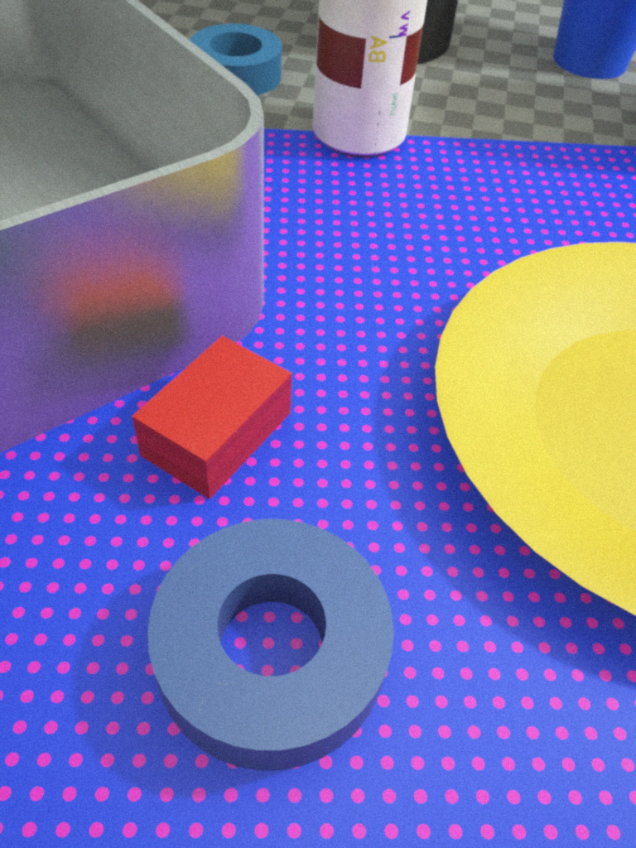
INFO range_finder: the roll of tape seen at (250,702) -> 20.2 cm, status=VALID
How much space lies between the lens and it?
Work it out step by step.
Depth: about 20.2 cm (given)
No estimate is needed, so the answer is 20.2 cm.
